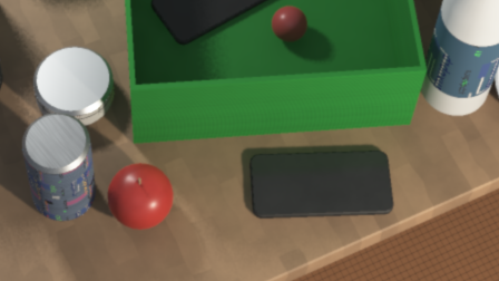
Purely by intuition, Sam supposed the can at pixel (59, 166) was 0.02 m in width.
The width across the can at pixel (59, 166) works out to 0.06 m.
